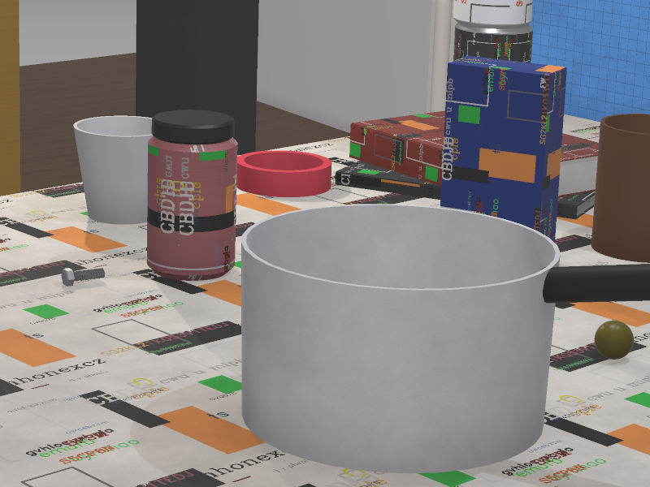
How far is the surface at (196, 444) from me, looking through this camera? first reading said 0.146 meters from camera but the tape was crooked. That's 1.157 meters.
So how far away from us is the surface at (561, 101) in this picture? It's roughly 1.537 meters from the lens.
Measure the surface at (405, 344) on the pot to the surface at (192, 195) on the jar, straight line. Roughly 0.407 meters in a straight line.
